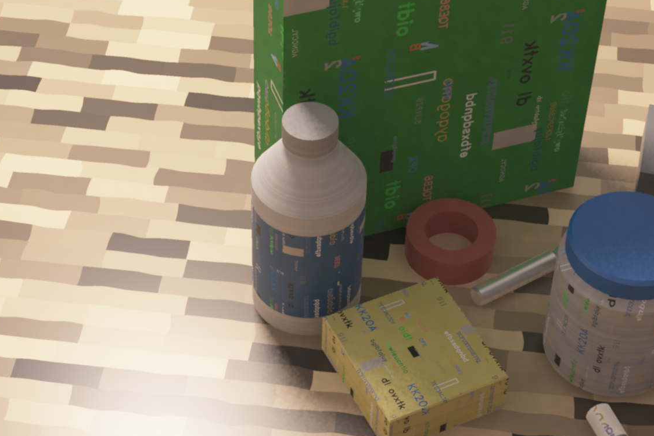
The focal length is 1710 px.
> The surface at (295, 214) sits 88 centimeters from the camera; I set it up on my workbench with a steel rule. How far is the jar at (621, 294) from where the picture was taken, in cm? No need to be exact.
Measured from the camera, the jar at (621, 294) is 86 centimeters away.
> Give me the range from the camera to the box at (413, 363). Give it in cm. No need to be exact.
The box at (413, 363) has a depth from the camera of 90 centimeters.
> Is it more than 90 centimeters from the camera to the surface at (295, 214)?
No.
